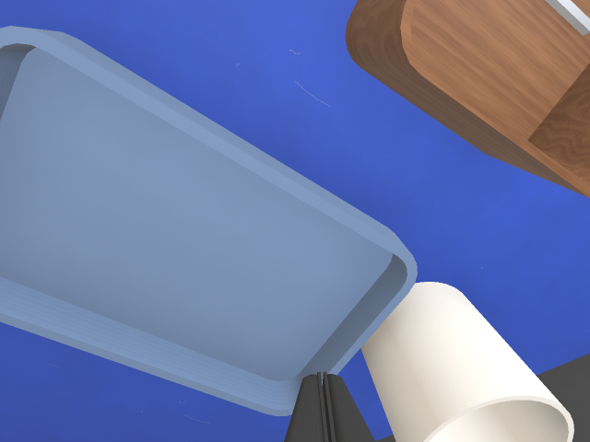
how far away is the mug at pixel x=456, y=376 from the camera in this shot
Approximately 19 centimetres.
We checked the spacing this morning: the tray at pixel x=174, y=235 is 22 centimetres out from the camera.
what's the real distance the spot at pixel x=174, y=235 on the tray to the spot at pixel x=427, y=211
Approximately 16 centimetres.
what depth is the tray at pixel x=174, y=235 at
22 centimetres.
